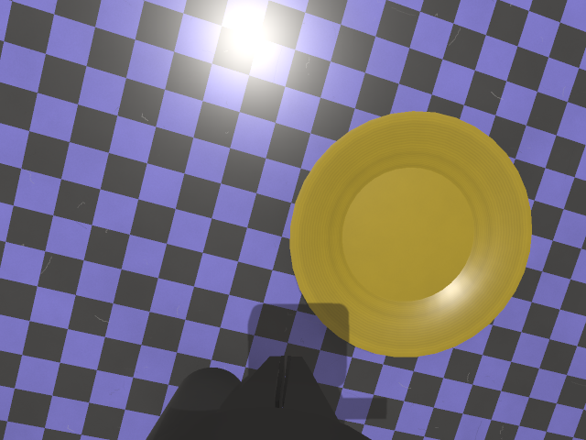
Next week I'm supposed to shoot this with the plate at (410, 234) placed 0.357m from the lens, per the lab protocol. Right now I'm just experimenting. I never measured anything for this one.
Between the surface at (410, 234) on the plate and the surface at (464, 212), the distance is 0.041m.
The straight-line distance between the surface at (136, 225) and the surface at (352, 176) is 0.146m.
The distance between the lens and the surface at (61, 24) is 0.284m.
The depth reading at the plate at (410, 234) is 0.31m.
